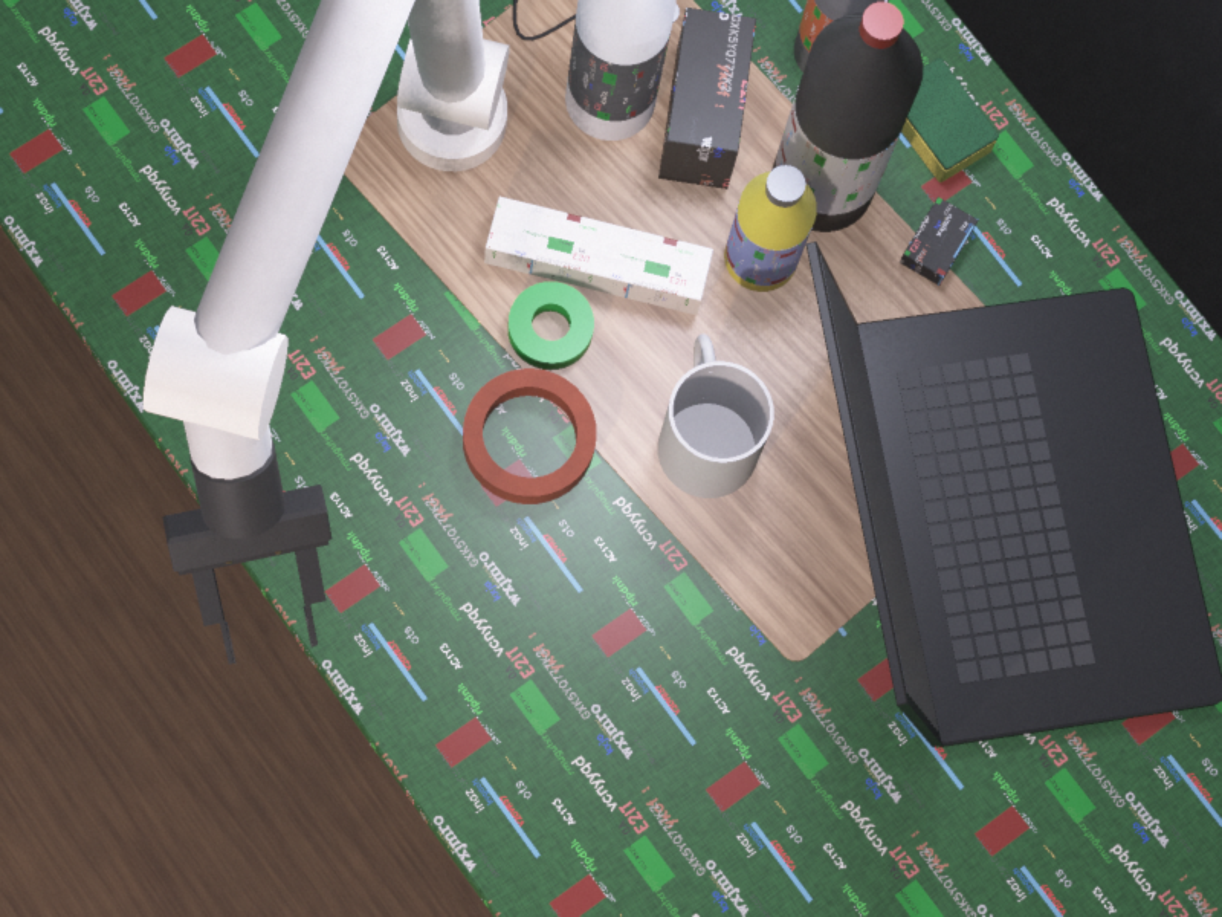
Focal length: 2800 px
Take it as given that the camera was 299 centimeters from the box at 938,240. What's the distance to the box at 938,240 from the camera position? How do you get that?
Distance ≈ 299.0 cm (as stated)
Answer: 299.0 cm
